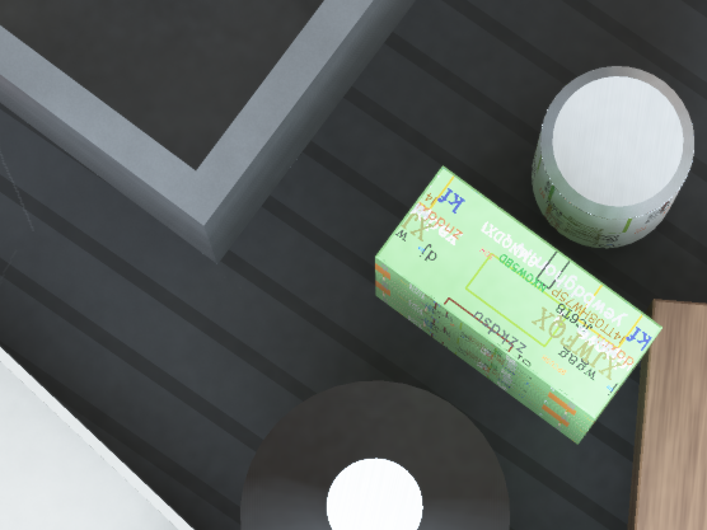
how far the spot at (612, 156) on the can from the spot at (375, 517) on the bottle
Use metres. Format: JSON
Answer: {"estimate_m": 0.23}
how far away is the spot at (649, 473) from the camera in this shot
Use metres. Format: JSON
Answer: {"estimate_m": 2.15}
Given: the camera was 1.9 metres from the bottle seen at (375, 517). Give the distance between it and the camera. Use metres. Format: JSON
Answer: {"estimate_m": 1.9}
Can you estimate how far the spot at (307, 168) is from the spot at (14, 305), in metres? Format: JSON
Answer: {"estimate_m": 0.12}
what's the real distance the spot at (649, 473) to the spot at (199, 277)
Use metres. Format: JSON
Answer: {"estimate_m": 0.19}
